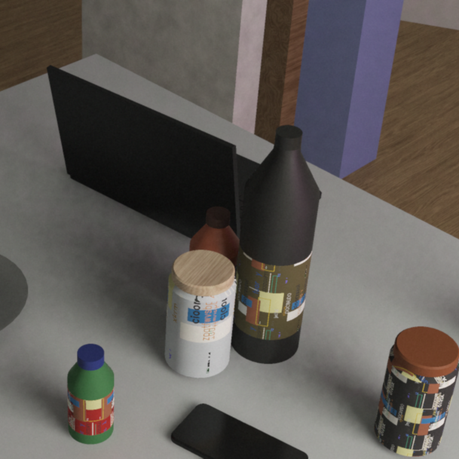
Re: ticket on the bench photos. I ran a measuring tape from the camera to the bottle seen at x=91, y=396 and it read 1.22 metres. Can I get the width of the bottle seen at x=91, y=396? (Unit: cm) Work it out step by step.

Distance from the camera = 122.0 cm (as stated)
Endpoints: (67, 394), (113, 394)
Apparent span = 113 − 67 = 46 px
Focal length ≈ 1100 px
True span = distance from the camera × apparent span ÷ focal length = 122.0 × 46 ÷ 1100 = 5.1 cm
